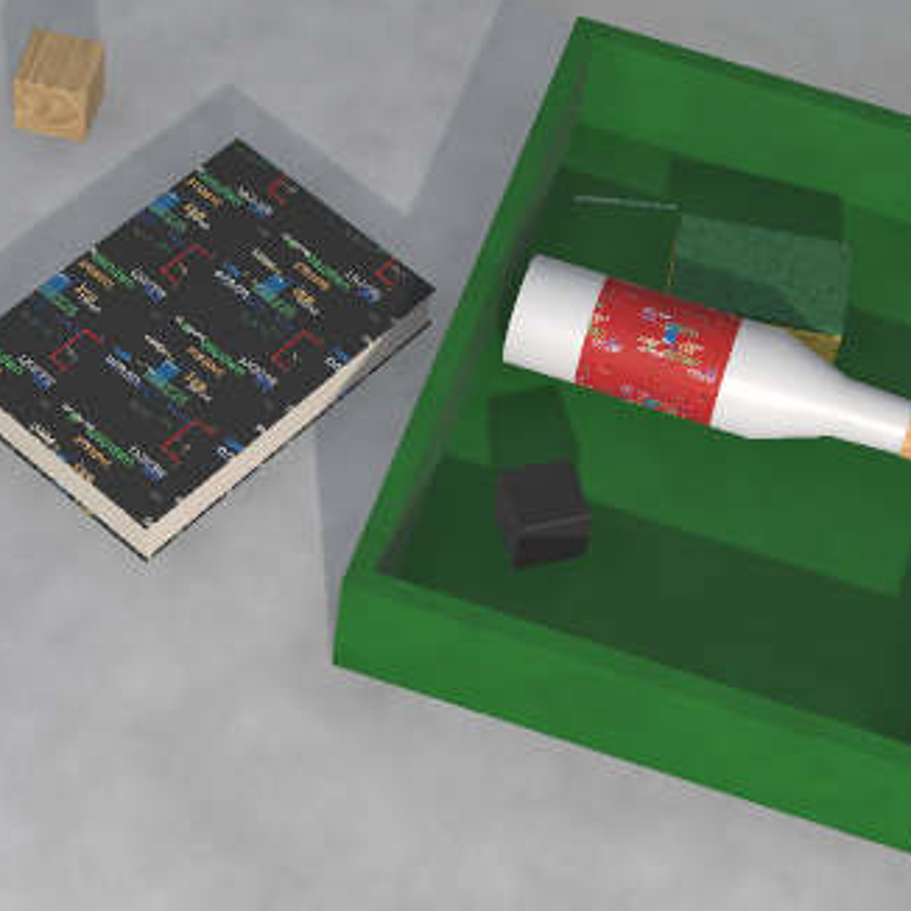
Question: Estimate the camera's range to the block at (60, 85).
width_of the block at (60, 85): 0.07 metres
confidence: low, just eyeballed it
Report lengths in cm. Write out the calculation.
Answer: Real size ≈ 4.9 cm
Opposite edges: (15, 75), (102, 94)
Size in pixels = √((102 - 15)² + (94 - 75)²) = 89 px
Focal length ≈ 3120 px
Distance = focal length · real size / size in pixels = 3120 · 4.9 / 89 = 171.8 cm
